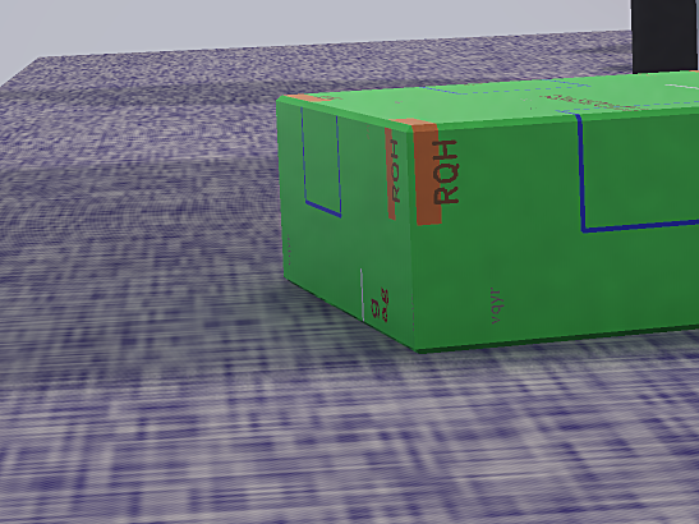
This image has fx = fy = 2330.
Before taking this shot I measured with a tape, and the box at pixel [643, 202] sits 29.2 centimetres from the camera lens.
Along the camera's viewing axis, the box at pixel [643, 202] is 29.2 centimetres out.
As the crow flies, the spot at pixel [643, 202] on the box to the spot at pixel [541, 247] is 1.5 centimetres.
